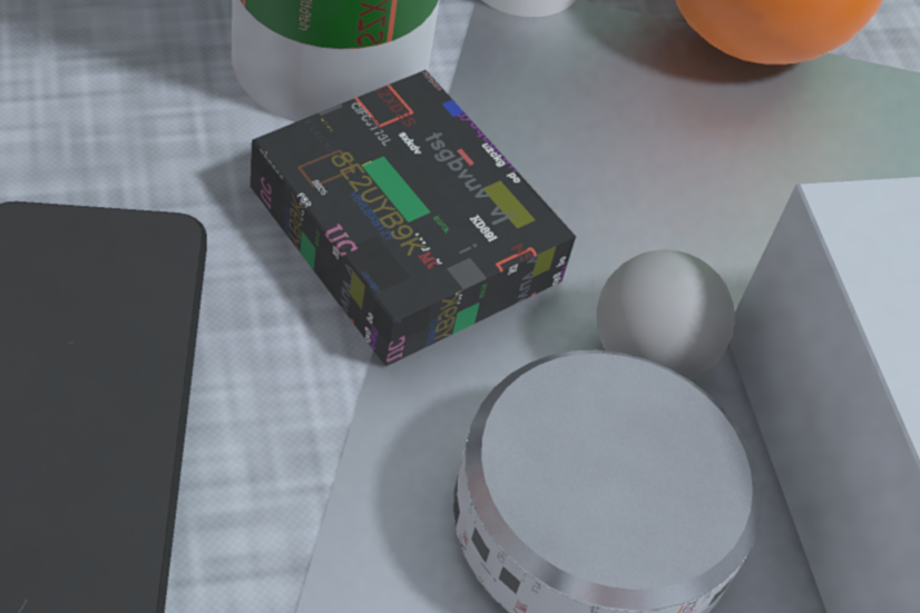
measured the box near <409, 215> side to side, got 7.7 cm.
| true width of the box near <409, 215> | 7.7 cm |
